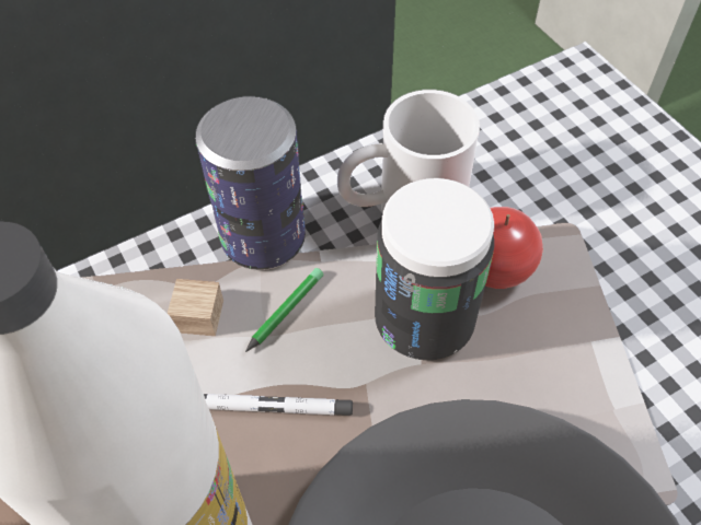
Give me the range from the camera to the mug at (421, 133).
~0.612 m
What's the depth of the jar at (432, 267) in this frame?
~0.461 m
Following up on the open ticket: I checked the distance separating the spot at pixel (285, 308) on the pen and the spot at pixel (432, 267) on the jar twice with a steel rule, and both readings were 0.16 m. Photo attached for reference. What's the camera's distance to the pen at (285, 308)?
~0.615 m
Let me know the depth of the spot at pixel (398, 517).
~0.527 m
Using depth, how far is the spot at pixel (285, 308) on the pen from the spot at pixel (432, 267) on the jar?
0.16 m
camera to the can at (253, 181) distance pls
~0.551 m
